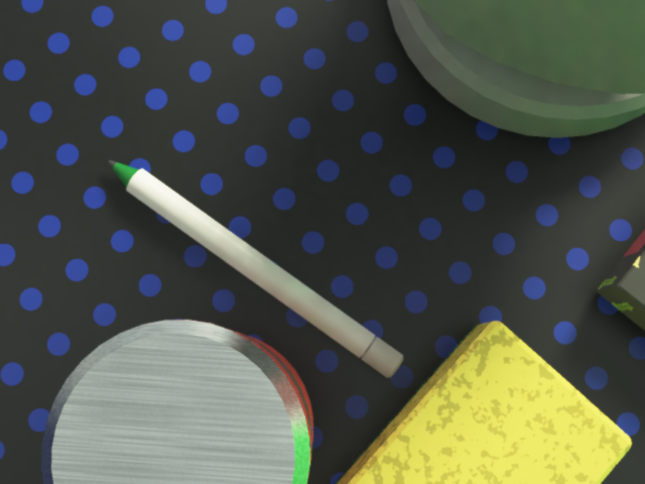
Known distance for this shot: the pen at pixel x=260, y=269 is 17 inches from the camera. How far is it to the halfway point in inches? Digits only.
8.5
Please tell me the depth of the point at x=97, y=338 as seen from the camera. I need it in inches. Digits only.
17.4
